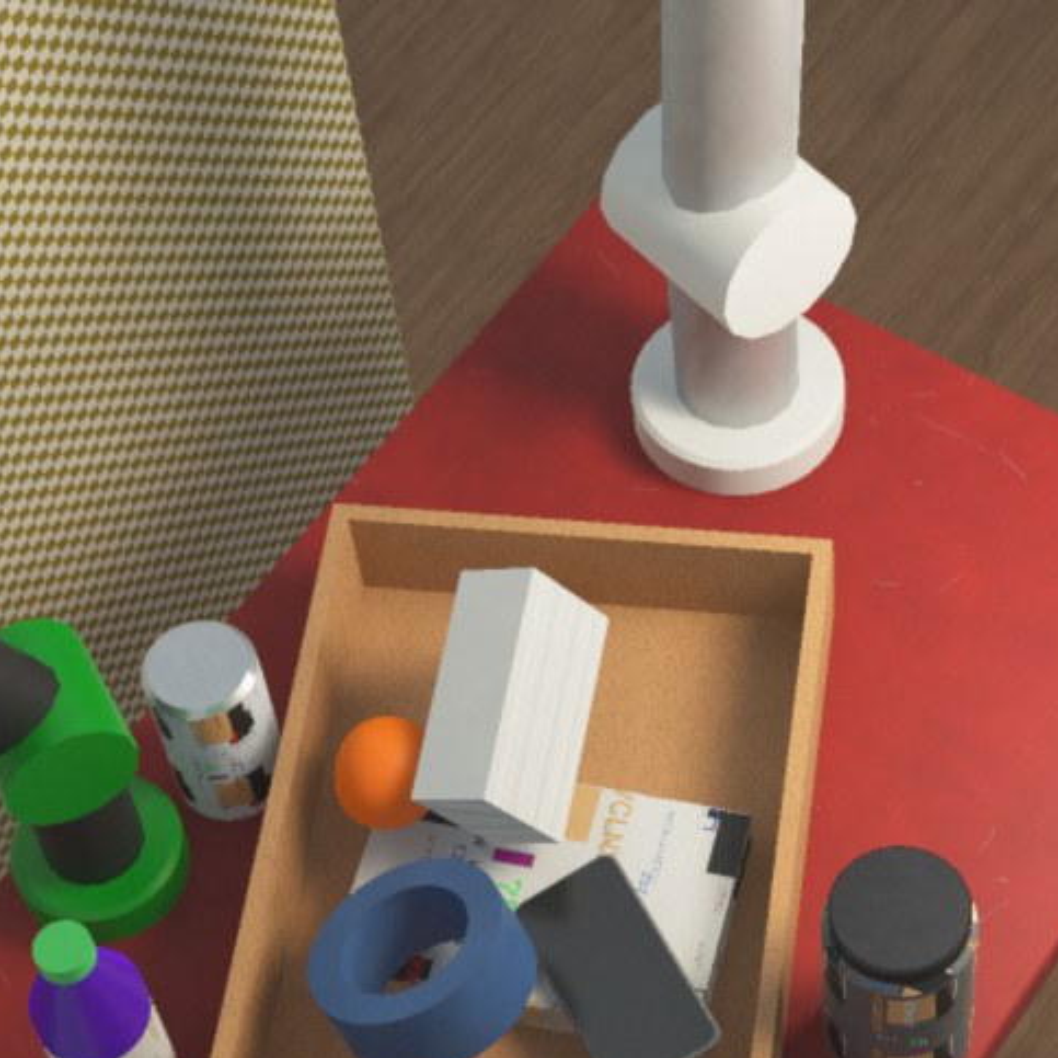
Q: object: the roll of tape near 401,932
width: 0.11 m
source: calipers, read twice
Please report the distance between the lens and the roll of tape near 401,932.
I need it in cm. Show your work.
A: Physical size ≈ 11.0 cm, as given
Endpoints: (336, 1026), (511, 909)
Size in the image = √((511 - 336)² + (1026 - 909)²) = 211 px
Focal length ≈ 3180 px
Depth = focal length × physical size / size in the image = 3180 × 11.0 / 211 = 165.8 cm
